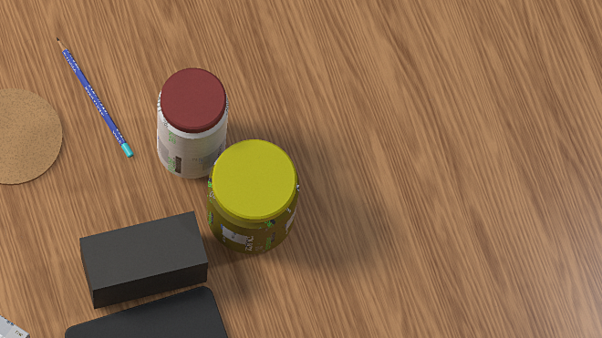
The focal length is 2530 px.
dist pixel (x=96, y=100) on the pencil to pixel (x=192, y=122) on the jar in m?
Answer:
~0.18 m.
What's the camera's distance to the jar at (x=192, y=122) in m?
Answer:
~2.36 m.
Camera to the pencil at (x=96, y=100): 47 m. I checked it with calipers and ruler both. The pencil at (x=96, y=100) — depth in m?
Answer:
It looks closer to 2.5 m, so I'd double-check that 47 m.
